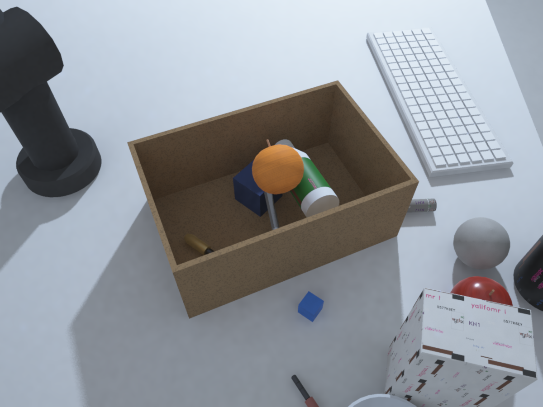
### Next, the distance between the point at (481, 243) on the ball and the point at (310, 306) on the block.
22.2 cm.

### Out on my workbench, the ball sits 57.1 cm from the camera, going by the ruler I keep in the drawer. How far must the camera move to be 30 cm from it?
27.1 cm.

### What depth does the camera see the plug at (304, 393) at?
51.7 cm.

